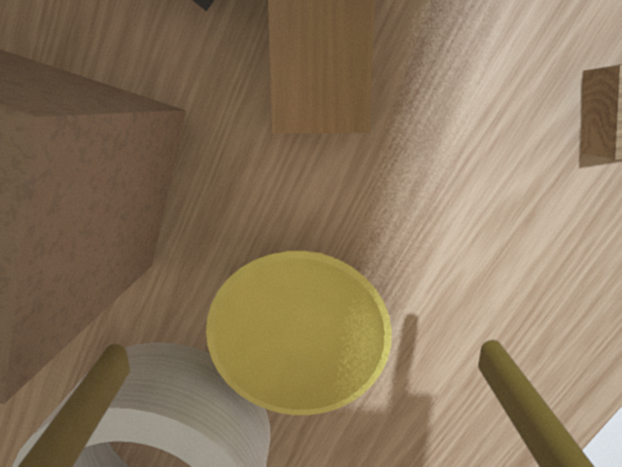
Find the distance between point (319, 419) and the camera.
approximately 0.223 metres

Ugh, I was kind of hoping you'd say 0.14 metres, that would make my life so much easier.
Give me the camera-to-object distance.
approximately 0.223 metres

